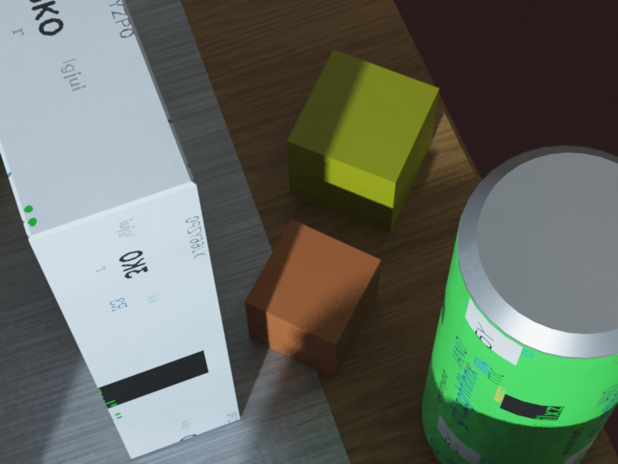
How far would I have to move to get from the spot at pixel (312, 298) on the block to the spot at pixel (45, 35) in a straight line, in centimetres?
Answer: 14.5 centimetres
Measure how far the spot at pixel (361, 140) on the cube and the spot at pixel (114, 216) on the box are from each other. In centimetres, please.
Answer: 16.2 centimetres
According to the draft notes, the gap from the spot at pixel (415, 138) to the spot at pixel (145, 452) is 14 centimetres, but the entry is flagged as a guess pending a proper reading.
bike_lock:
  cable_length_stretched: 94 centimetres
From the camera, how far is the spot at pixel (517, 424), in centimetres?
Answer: 35.1 centimetres
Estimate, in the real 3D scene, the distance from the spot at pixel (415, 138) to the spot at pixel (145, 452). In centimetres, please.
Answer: 12.9 centimetres
